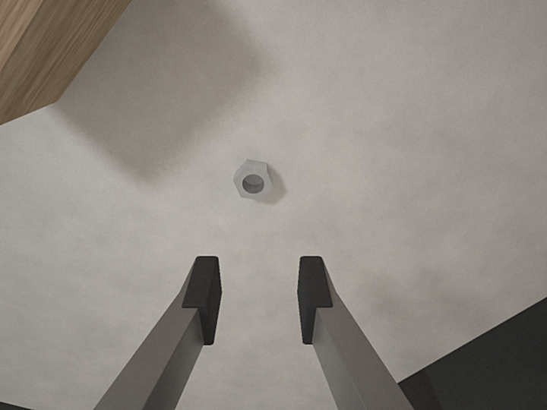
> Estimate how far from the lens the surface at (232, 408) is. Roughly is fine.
It's about 43 cm away.
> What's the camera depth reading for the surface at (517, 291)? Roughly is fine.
Estimated at 31 cm.
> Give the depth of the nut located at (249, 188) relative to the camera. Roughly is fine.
The nut located at (249, 188) sits about 23 cm away.
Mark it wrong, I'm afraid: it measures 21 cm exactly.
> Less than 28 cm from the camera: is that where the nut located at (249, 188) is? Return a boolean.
true
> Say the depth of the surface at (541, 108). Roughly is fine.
Depth: 19 cm.
